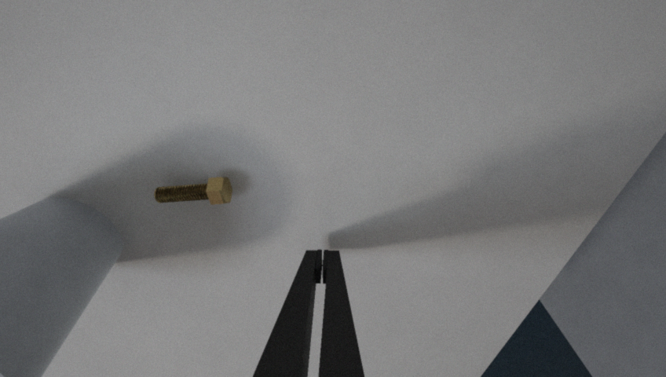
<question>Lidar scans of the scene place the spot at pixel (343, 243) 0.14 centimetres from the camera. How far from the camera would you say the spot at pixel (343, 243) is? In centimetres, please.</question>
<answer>I think there's been a mix-up: it looks like 16.5 centimetres, not 0.14 centimetres.</answer>
